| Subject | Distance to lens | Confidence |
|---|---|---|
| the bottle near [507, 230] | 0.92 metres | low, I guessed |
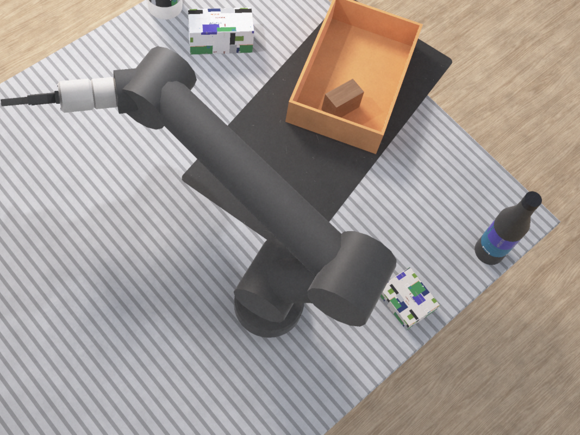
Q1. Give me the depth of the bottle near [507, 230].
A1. 1.42 metres

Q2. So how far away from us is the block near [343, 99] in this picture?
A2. 1.61 metres

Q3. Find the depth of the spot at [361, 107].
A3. 1.67 metres

